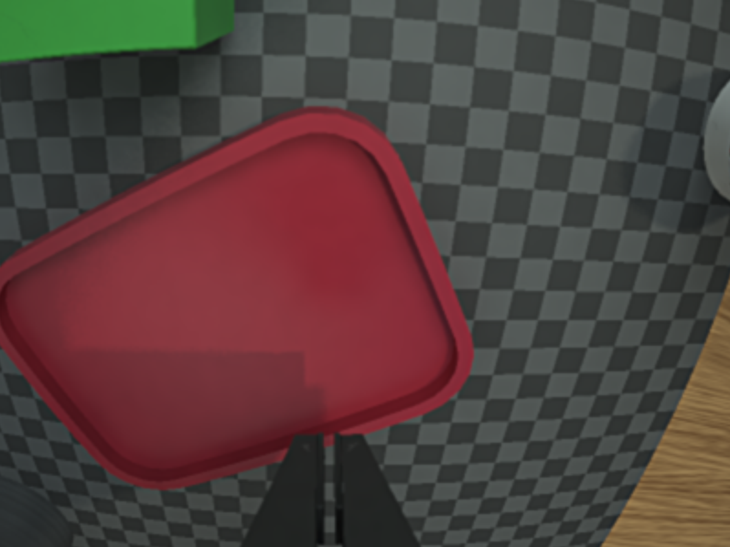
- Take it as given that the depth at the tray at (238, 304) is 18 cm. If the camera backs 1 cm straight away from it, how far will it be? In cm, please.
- 19 cm.
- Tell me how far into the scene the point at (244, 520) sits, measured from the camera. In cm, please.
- Around 23.8 cm.
